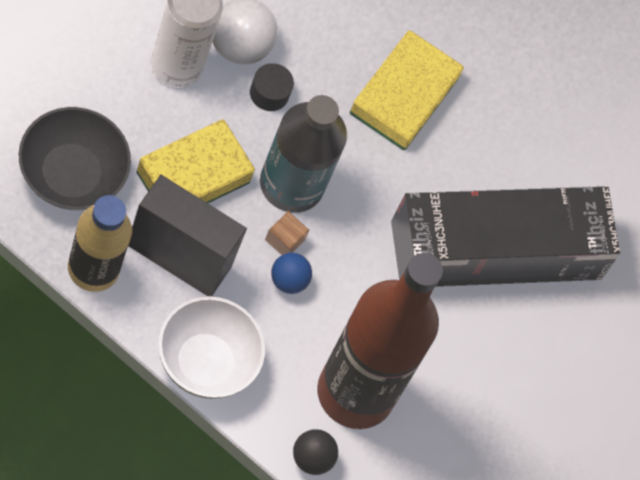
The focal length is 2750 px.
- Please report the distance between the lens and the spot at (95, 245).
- 2.51 m
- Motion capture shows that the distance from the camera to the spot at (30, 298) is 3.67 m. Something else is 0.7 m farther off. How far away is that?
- 4.37 m
